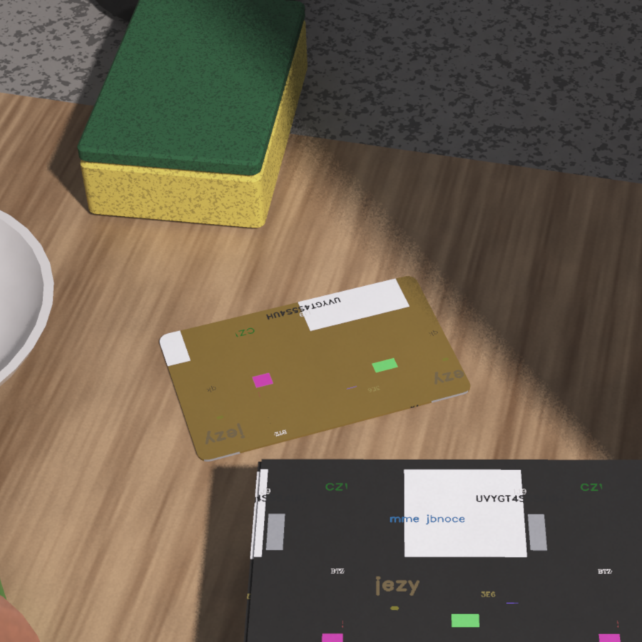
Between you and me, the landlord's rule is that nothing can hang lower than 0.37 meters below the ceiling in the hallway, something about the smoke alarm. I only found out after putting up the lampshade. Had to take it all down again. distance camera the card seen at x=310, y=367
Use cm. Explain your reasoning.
Real size ≈ 8.6 cm
Edge pixels: (179, 400), (442, 330)
Size in pixels = √((442 − 179)² + (400 − 330)²) = 272 px
Focal length ≈ 1530 px
Depth = focal length × real size ÷ size in pixels = 1530 × 8.6 ÷ 272 = 48.4 cm
